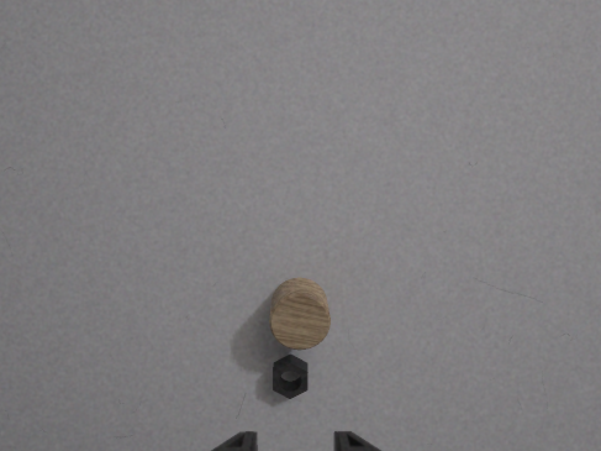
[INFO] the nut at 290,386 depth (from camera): 11 inches
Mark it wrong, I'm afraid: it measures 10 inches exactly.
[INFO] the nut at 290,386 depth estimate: 10 inches
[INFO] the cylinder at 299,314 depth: 9 inches
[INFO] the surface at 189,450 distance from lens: 11 inches
